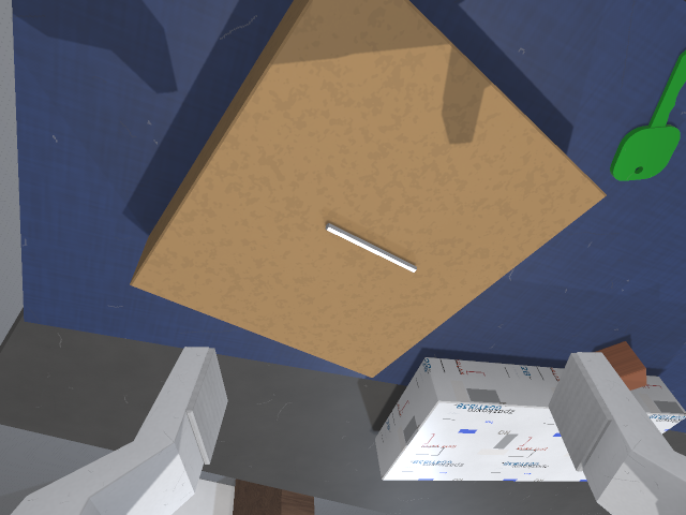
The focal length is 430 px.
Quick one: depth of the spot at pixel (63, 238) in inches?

7.9

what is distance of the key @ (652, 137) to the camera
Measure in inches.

7.6

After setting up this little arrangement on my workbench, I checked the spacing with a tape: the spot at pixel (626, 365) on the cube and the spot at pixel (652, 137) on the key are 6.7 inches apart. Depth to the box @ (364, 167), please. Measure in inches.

6

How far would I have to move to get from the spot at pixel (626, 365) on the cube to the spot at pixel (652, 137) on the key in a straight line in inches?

6.7

